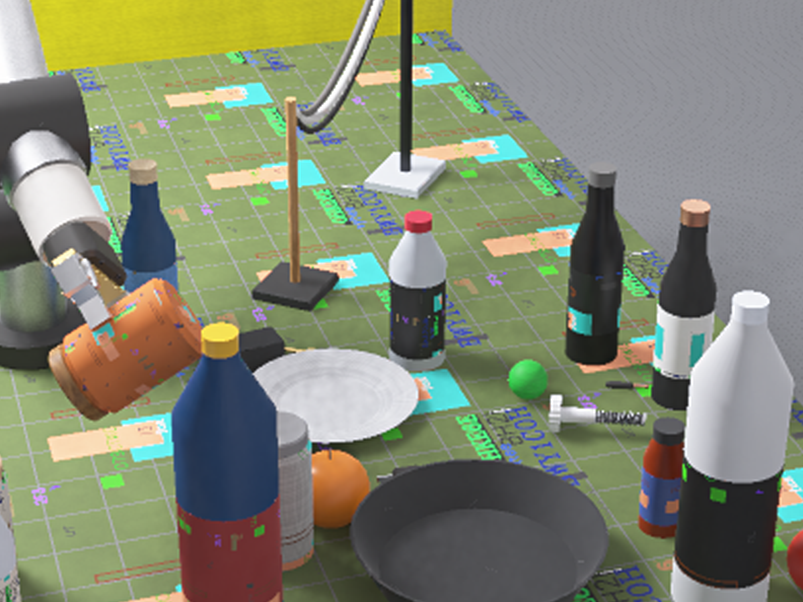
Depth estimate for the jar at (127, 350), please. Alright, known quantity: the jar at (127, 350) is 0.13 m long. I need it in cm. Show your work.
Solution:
Physical size ~ 13.0 cm (given)
Edge pixels: (66, 392), (190, 308)
Apparent size = sqrt((190 - 66)**2 + (392 - 308)**2) = 150 px
Focal length ~ 1800 px
Depth = focal length * physical size / apparent size = 1800 * 13.0 / 150 = 156.0 cm
